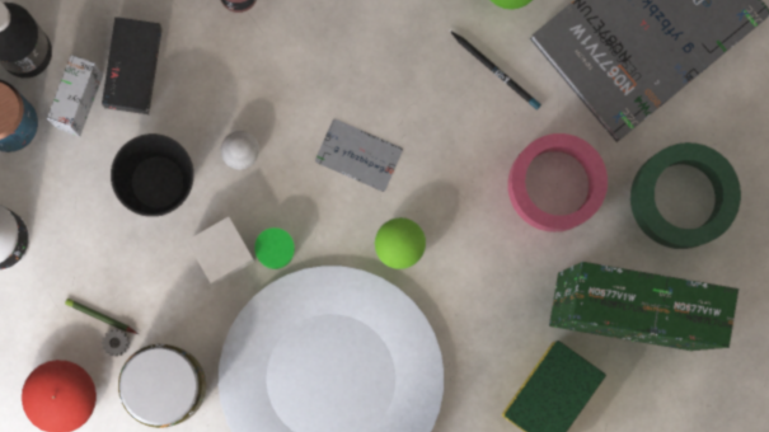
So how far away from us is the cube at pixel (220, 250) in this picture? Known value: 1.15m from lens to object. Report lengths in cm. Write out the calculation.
Distance = 115.0 cm (as stated)
Answer: 115.0 cm
